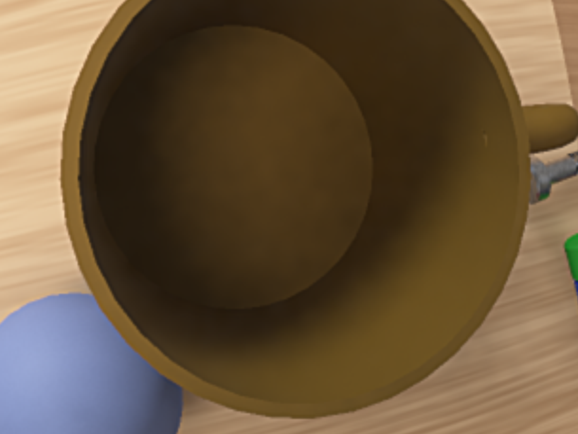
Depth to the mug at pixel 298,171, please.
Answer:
193 mm
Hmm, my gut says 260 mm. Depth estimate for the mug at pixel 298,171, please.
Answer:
193 mm
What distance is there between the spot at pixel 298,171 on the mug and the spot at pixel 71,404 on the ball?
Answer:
96 mm
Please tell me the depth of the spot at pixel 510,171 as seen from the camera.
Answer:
128 mm
